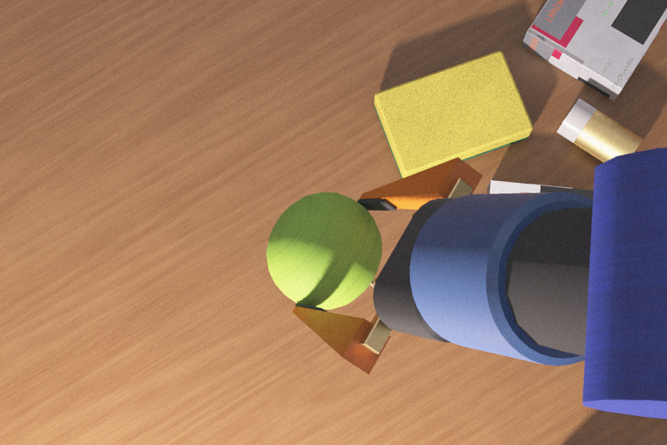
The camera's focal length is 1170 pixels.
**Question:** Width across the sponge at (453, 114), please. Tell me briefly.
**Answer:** roughly 7.6 cm

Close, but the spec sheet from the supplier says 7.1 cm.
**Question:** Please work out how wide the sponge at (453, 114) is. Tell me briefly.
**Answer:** Based on your figure, 7.1 cm.

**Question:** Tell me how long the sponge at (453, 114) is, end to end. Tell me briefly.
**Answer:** 10.7 cm.

